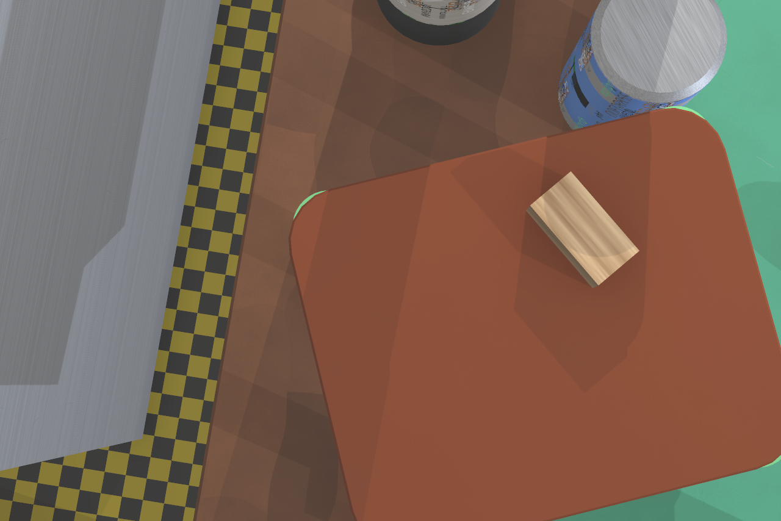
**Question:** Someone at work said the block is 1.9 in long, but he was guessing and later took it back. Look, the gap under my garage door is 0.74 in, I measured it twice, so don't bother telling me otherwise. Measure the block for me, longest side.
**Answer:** ~1.6 in

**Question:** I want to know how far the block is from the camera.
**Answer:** ~18.2 in

